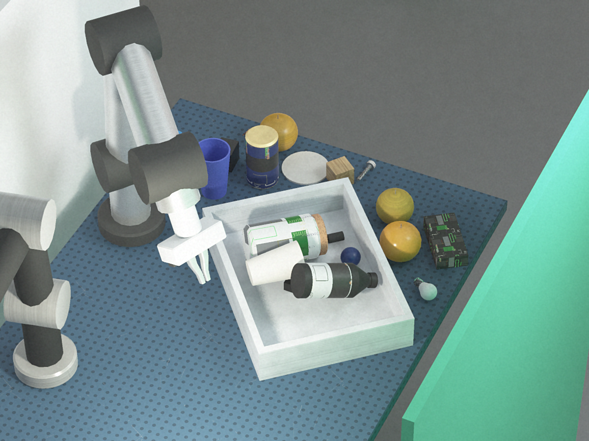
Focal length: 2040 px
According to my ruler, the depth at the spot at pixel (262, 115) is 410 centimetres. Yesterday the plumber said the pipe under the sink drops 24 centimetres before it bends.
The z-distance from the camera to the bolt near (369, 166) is 305 centimetres.
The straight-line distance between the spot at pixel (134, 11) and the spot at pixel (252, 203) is 38 centimetres.
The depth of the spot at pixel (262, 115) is 410 centimetres.
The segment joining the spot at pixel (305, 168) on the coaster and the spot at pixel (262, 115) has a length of 105 centimetres.
